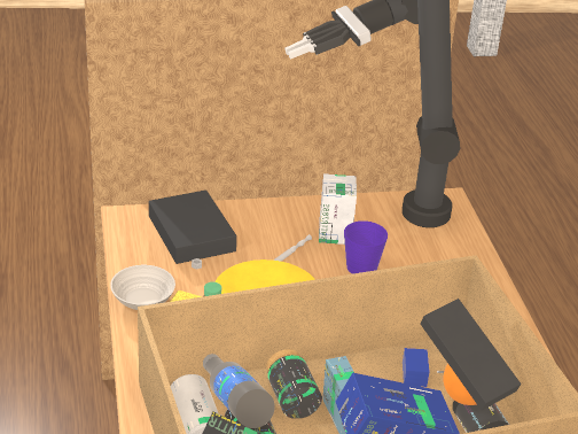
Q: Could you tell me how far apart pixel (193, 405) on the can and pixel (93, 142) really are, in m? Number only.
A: 0.9
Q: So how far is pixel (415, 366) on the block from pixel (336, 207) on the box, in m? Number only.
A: 0.42
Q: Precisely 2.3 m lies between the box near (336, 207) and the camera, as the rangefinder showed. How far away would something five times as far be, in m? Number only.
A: 11.5
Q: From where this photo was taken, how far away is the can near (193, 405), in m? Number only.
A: 1.85
